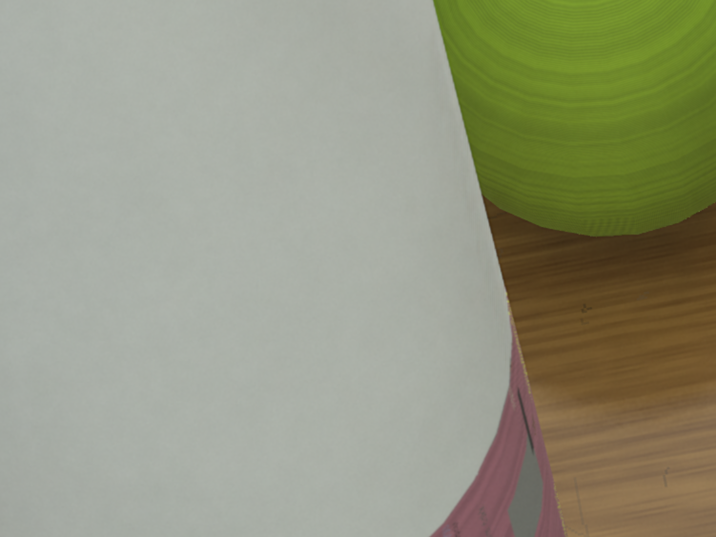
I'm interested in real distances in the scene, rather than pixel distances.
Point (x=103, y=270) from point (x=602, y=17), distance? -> ~24.2 centimeters
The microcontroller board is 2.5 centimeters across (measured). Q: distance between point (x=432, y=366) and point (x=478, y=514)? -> ~4.2 centimeters
